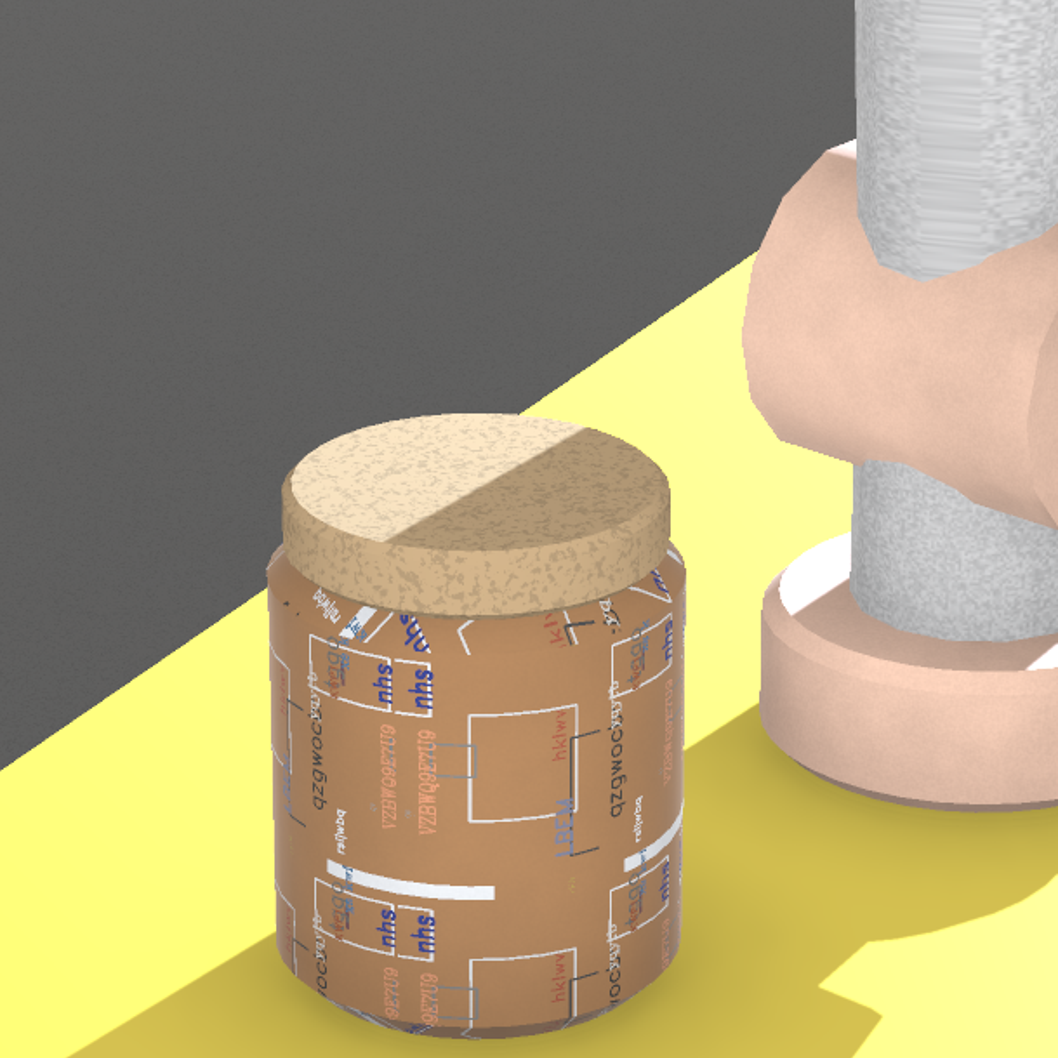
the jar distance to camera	101.3 cm
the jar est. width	8.5 cm
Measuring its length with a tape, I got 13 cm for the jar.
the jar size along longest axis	13 cm
